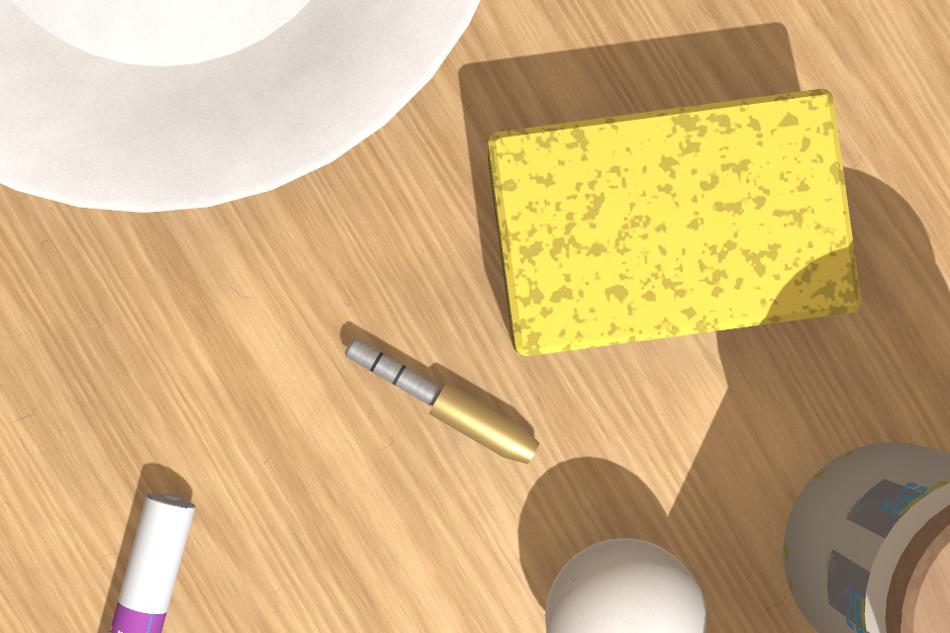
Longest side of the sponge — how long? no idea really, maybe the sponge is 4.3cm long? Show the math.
Depth: about 36.2 cm
Edges: (500, 245), (846, 199)
Apparent size = sqrt((846 - 500)^2 + (245 - 199)^2) = 349 px
Focal length: about 1330 px
Actual size = depth * apparent size / focal length = 36.2 * 349 / 1330 = 9.5 cm
